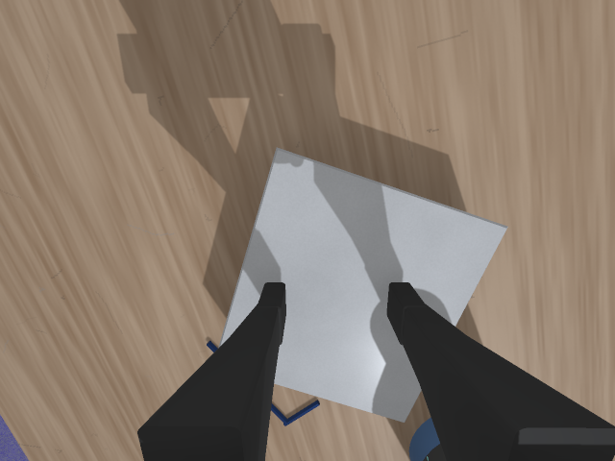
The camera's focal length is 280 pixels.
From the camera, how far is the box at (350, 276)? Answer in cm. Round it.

11 cm.

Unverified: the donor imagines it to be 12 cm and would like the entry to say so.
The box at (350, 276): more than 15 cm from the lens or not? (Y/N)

N.

